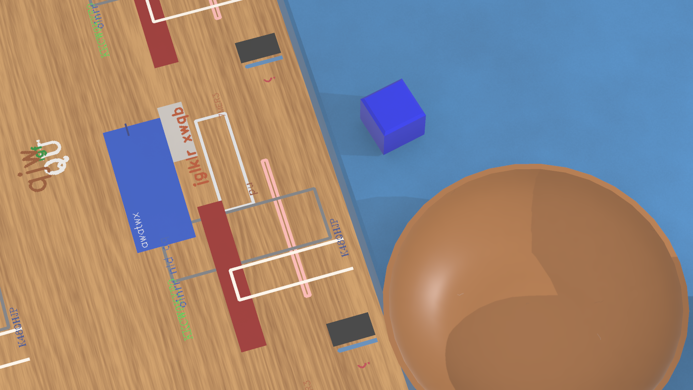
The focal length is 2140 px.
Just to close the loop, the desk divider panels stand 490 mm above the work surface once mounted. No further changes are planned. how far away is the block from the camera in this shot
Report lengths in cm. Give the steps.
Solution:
Physical size ≈ 3.1 cm
Opposite edges: (367, 129), (417, 103)
Size in pixels = √((417 − 367)² + (129 − 103)²) = 56 px
Distance from the camera = focal length × physical size / size in pixels = 2140 × 3.1 / 56 = 118.5 cm
